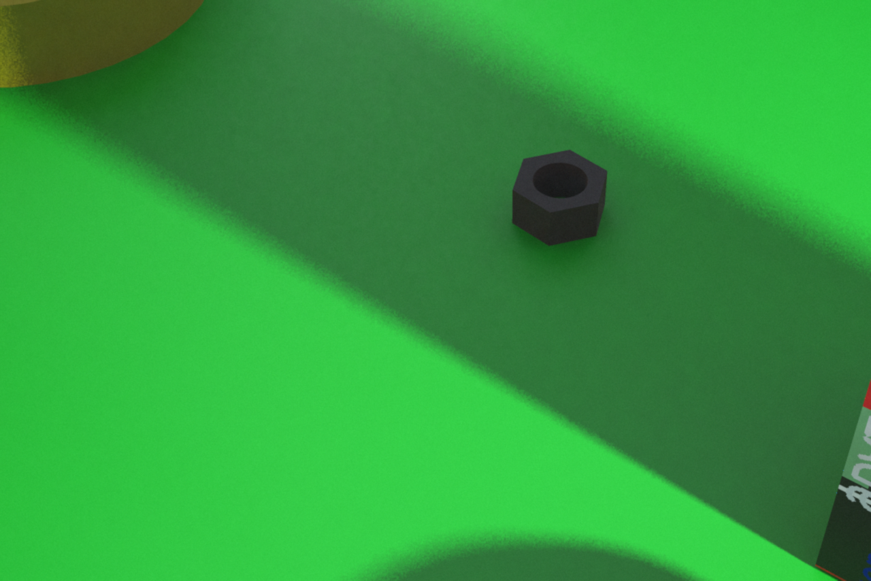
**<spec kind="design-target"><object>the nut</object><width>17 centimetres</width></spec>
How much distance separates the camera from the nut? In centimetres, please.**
30.4 cm, roughly.

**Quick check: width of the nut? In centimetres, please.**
Close to 2 cm.

